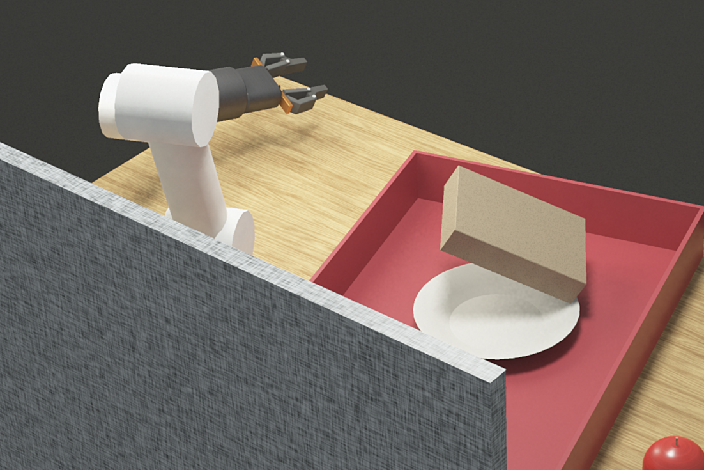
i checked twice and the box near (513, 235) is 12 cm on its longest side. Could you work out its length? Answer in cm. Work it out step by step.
Actual size ≈ 12.0 cm (given)
So the length is 12.0 cm.
